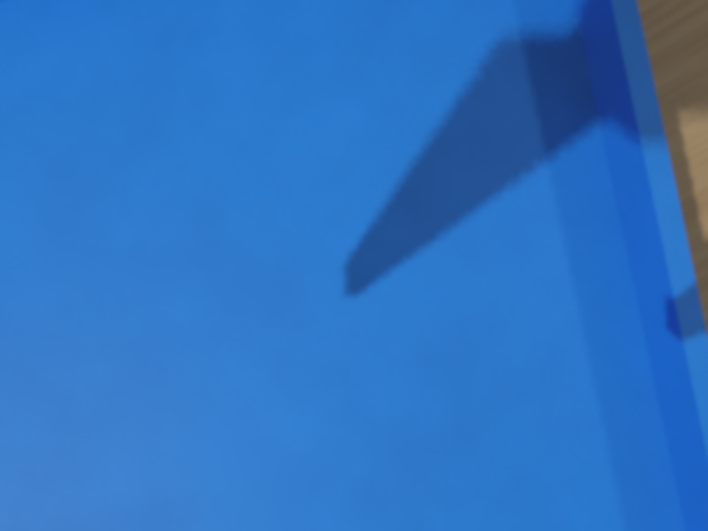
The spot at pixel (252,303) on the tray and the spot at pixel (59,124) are 0.087m apart.
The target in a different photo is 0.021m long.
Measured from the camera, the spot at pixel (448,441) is 0.195m away.
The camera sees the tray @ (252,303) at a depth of 0.192m.
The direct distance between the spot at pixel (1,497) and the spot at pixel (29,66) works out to 0.145m.
